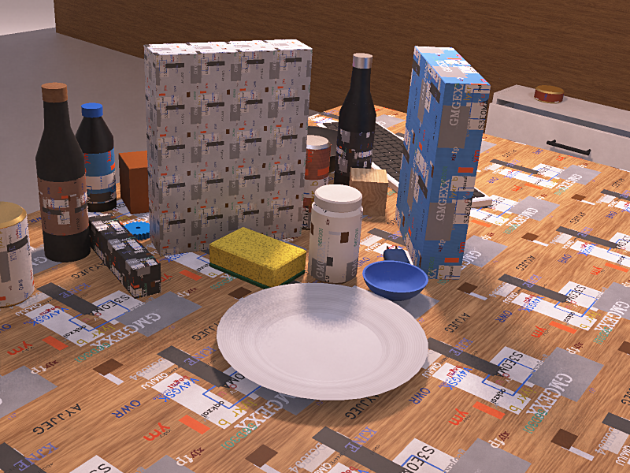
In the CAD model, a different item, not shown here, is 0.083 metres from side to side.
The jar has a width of 0.065 metres.
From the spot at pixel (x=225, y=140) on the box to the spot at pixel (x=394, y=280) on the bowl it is 0.291 metres.
